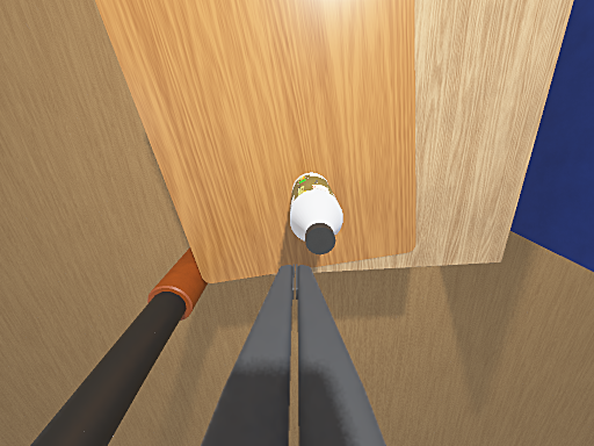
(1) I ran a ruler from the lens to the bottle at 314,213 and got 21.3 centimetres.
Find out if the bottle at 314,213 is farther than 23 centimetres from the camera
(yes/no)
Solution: No
